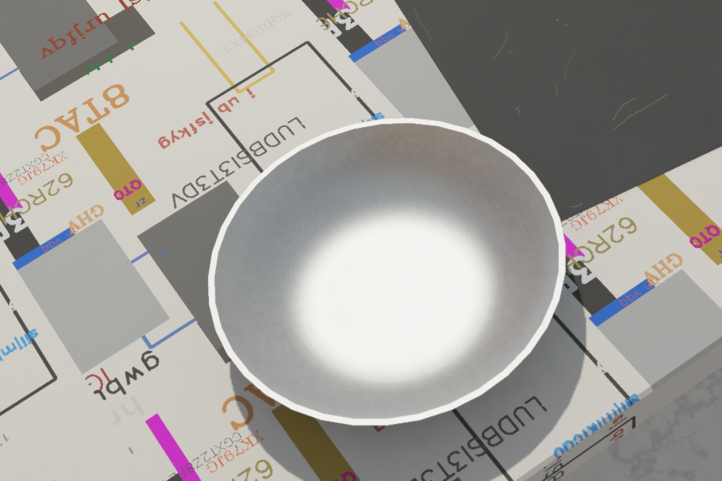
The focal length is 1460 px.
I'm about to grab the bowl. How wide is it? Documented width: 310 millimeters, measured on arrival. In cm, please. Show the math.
True size ≈ 31.0 cm (as stated)
No estimate is needed, so the answer is 31.0 cm.
